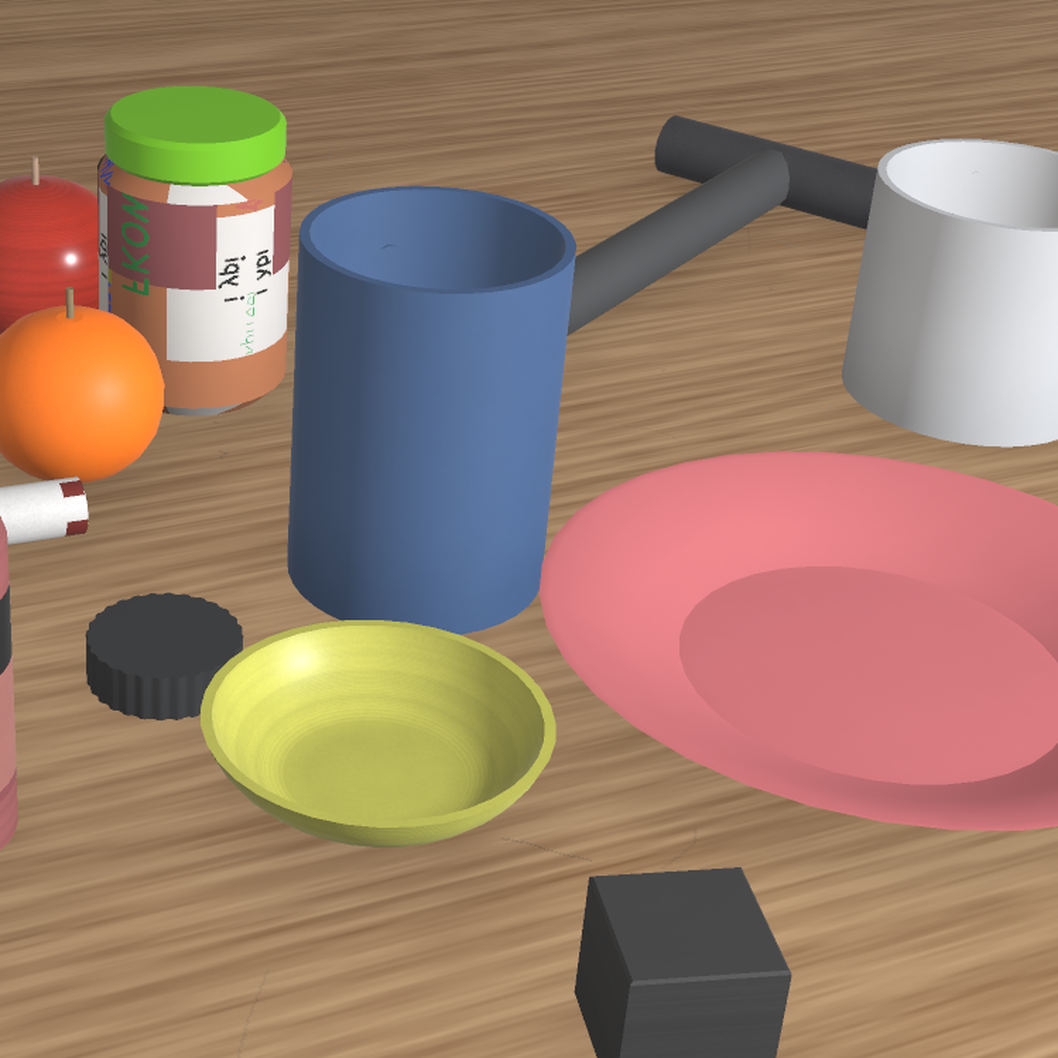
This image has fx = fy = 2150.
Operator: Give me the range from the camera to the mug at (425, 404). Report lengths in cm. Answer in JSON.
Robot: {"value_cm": 60.4}
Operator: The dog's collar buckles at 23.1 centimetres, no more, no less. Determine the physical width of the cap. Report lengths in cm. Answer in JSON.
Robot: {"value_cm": 4.1}
